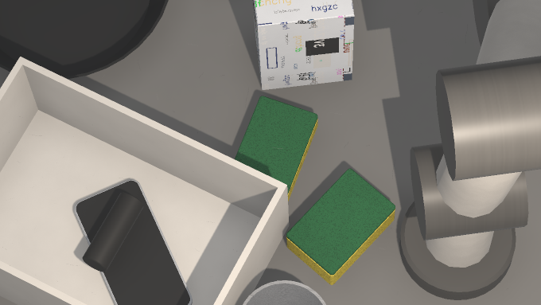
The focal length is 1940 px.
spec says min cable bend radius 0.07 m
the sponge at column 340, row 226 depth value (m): 1.94
